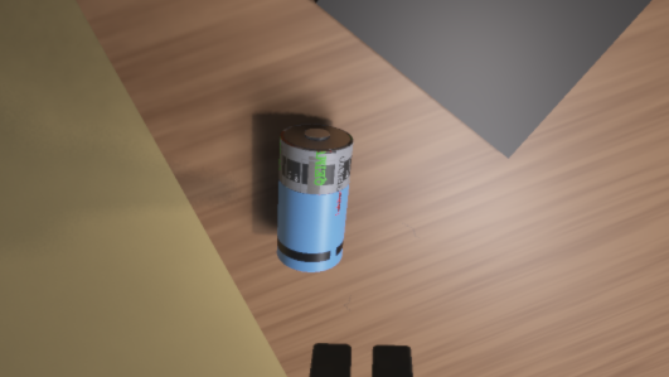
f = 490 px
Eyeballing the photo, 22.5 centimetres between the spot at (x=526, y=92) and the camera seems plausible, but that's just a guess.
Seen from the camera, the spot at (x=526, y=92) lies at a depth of 19 centimetres.
